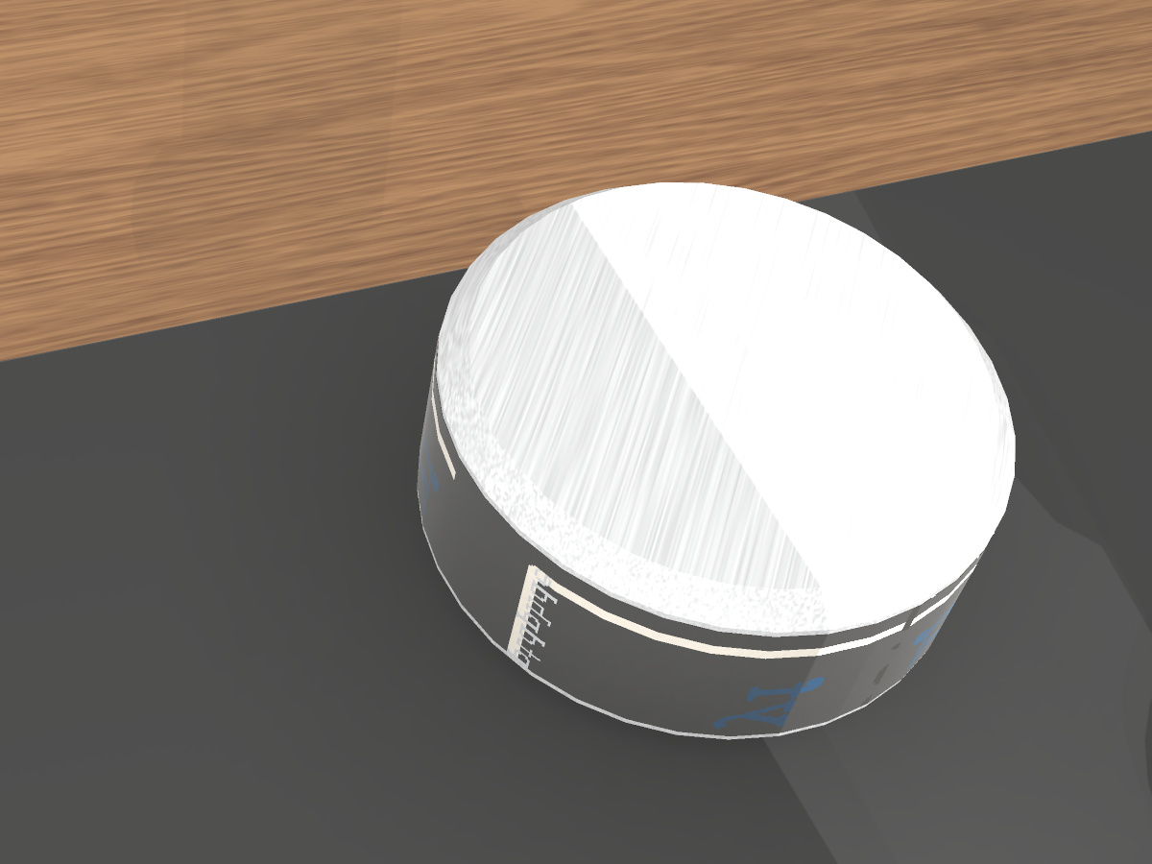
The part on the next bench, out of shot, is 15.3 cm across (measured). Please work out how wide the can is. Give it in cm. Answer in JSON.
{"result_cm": 8.1}

